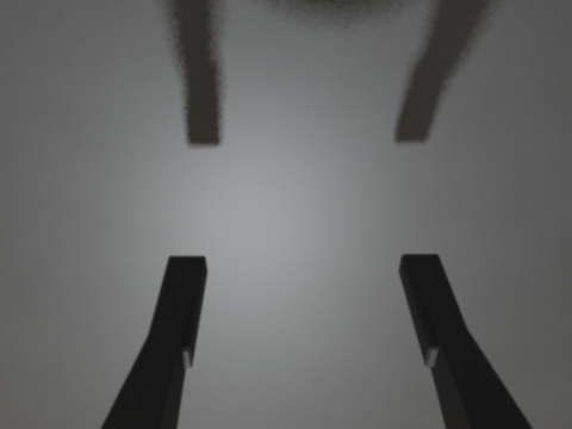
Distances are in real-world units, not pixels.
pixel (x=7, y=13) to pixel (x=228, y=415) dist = 7 inches.
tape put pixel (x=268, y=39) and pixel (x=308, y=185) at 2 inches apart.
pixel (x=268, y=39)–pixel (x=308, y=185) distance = 2 inches.
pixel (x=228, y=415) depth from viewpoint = 10 inches.
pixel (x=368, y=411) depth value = 10 inches.
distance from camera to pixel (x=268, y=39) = 6 inches.
